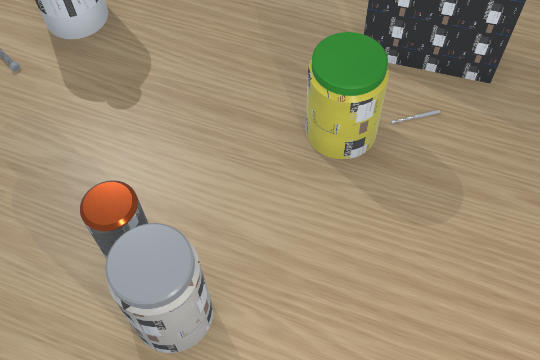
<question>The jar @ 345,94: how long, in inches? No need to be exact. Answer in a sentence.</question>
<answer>The true length of the jar @ 345,94, not its pixel size, is 6 inches.</answer>
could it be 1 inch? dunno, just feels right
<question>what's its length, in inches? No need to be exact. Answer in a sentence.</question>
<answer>Along its longest axis, the jar @ 345,94 measures 6 inches.</answer>
